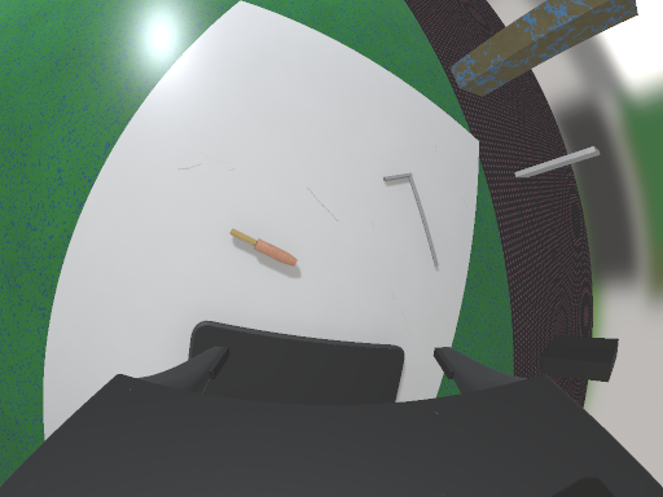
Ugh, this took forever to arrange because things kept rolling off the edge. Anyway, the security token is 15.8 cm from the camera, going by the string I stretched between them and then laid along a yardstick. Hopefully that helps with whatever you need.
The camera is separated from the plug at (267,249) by 16.2 cm.
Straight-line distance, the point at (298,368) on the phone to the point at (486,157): 192.1 cm.
